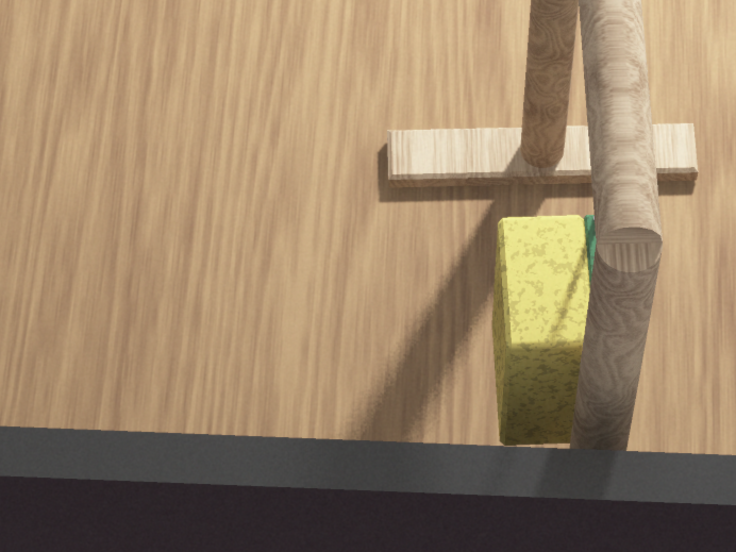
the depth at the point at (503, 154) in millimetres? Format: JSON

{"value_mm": 1291}

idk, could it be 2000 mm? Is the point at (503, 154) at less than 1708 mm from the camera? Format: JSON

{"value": true}

